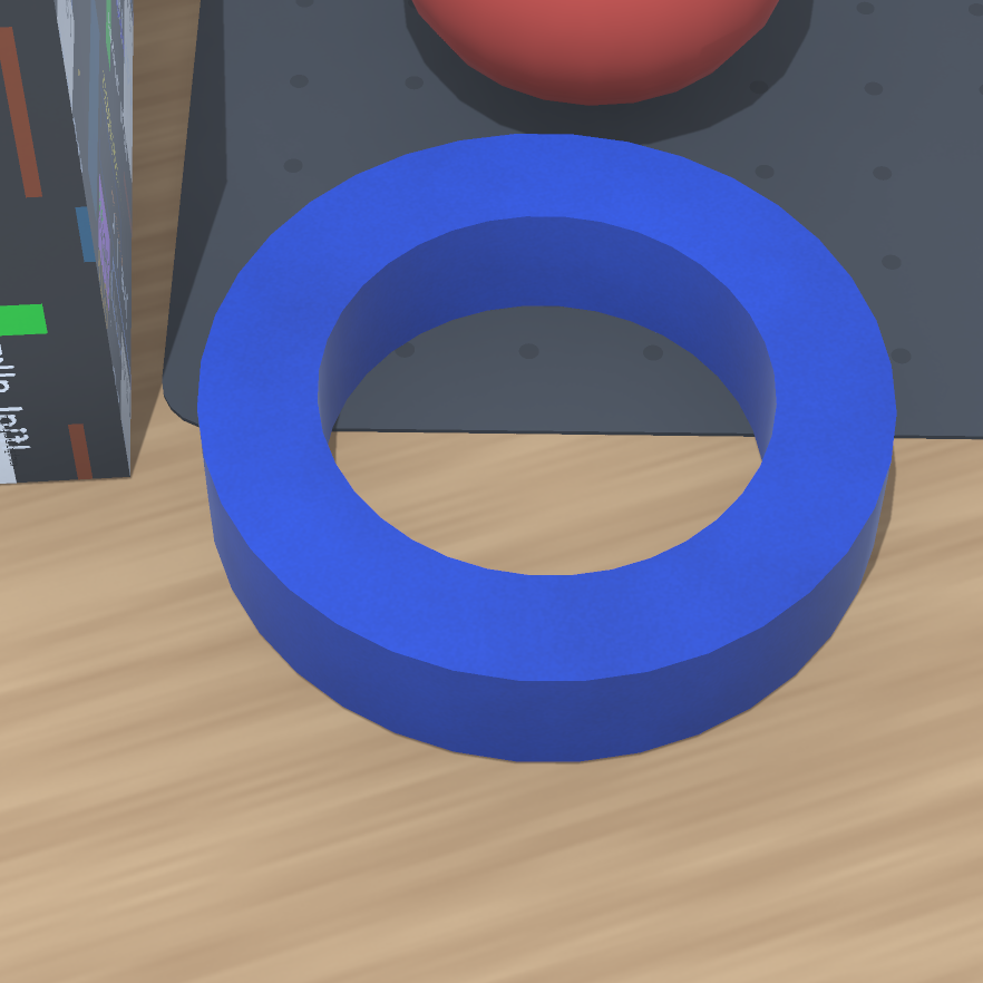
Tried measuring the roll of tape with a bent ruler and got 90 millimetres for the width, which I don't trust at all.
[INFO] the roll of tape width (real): 114 millimetres
